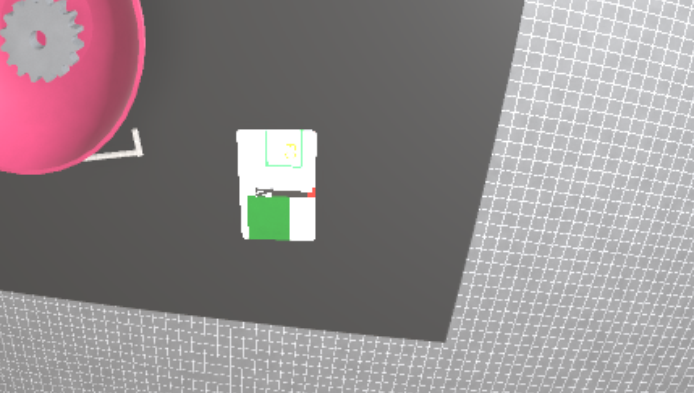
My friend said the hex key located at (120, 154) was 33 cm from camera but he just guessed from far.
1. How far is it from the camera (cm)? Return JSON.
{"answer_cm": 44.7}
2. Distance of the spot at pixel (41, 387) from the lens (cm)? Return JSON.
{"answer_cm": 182.7}
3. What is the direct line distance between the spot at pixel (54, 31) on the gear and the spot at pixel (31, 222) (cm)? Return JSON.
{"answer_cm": 16.3}
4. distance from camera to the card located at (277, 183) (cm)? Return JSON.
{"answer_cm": 45.9}
